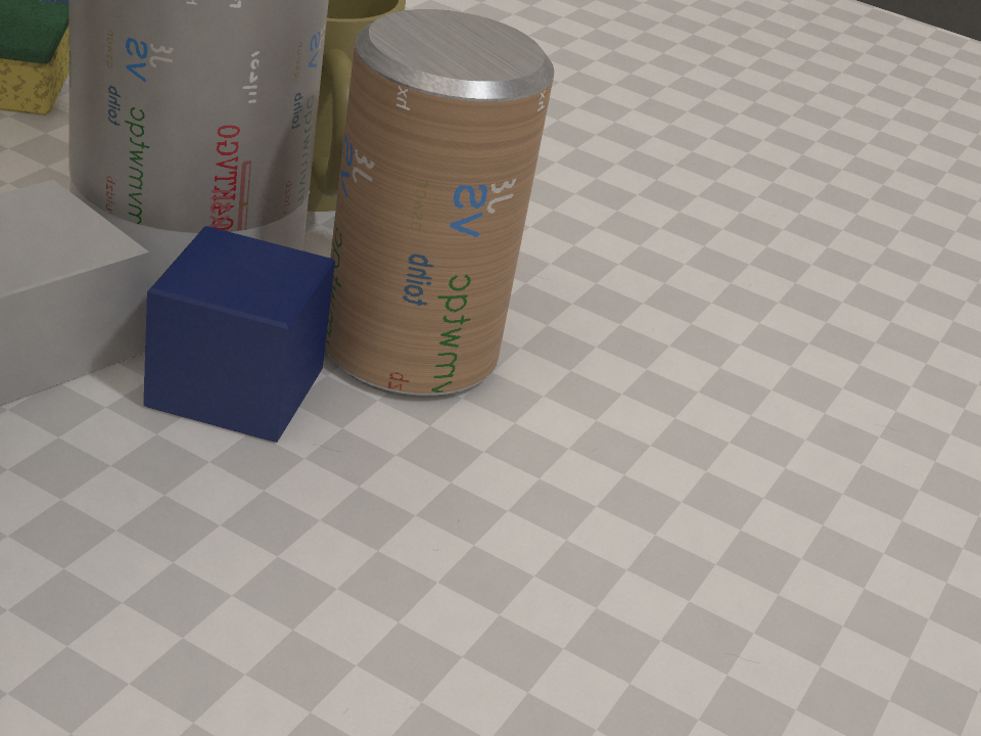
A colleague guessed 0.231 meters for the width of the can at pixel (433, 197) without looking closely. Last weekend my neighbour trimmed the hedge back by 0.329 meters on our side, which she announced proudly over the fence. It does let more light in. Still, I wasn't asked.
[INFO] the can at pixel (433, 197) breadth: 0.064 meters.
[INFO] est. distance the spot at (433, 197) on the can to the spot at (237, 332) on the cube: 0.076 meters.
